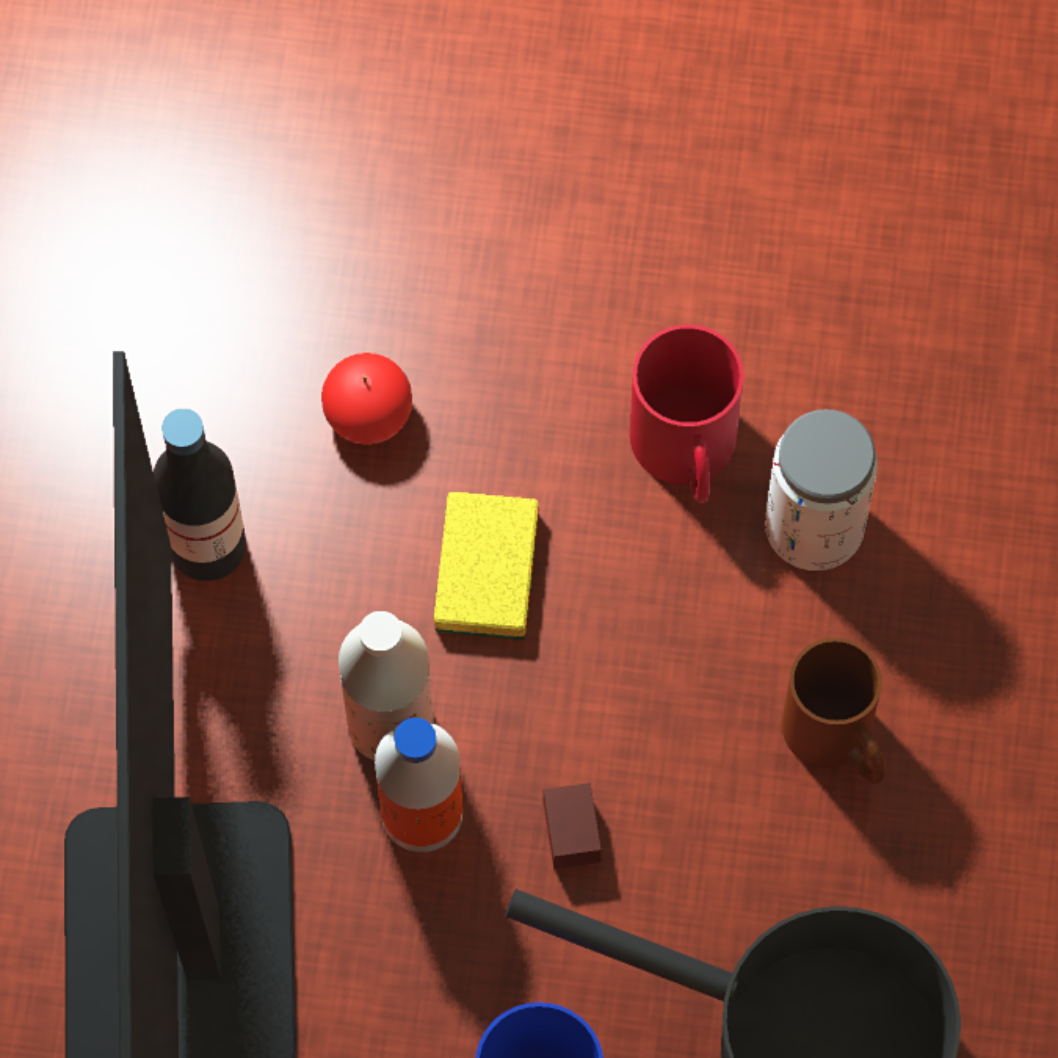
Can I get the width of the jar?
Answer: It measures about 0.07 metres.
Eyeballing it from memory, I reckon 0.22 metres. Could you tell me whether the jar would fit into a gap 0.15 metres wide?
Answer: yes
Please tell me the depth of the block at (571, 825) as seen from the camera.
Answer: That's 2.98 metres.
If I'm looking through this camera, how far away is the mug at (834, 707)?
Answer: It's roughly 3.04 metres from the lens.
